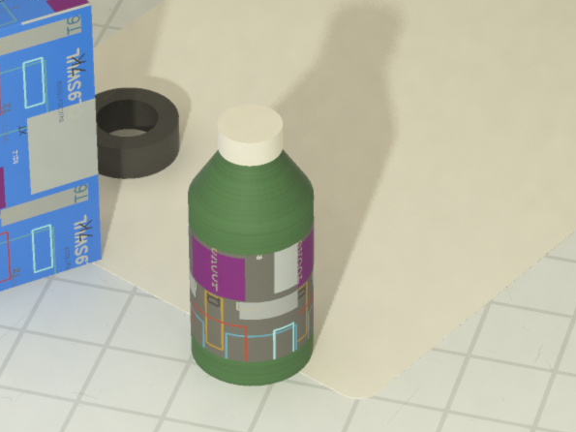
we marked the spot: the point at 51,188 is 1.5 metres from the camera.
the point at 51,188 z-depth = 1.5 metres
